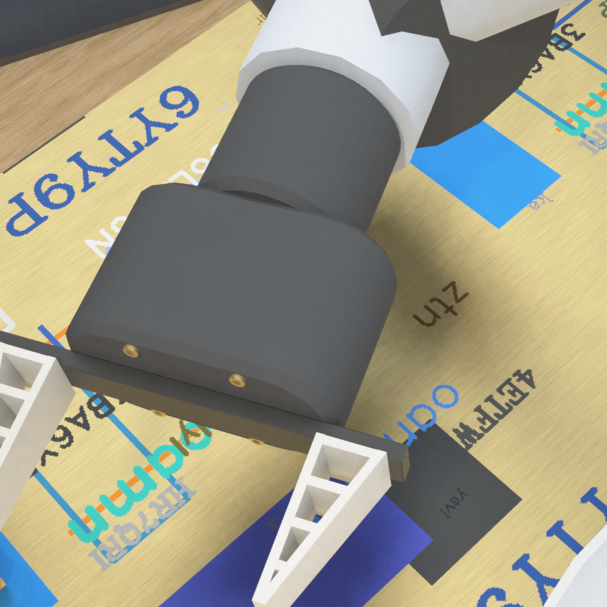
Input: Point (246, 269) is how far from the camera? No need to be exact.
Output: 14in.
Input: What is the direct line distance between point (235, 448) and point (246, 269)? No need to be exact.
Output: 5in.
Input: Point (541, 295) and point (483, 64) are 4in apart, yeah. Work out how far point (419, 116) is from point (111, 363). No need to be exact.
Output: 5in.
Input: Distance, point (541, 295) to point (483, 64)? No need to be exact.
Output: 4in.
